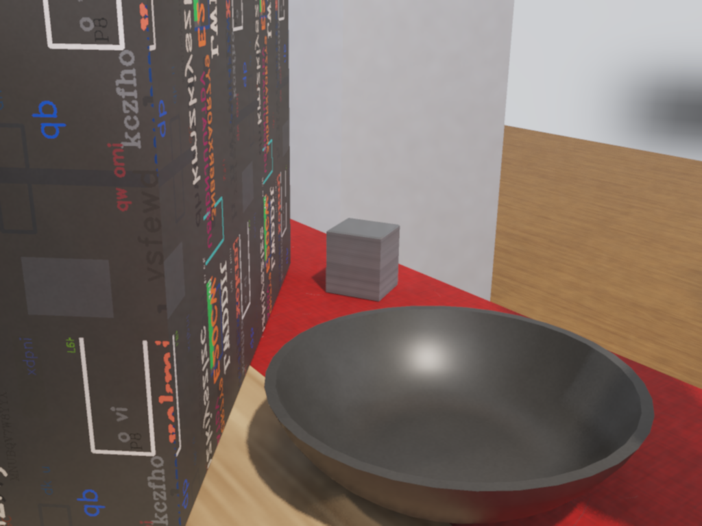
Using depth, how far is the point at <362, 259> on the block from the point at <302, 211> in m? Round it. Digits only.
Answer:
1.78
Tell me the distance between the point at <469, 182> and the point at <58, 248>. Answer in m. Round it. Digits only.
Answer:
2.11
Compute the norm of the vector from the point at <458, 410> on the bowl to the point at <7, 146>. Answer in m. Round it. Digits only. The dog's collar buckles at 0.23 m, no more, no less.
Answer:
0.15
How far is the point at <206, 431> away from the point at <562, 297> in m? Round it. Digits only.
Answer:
2.43
